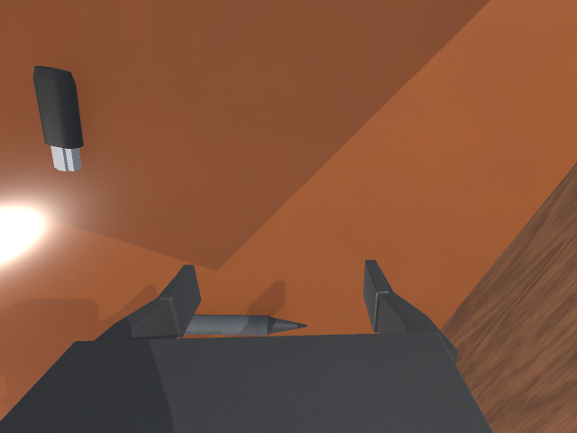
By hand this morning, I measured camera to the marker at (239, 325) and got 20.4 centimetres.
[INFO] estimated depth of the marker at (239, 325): 20.4 centimetres
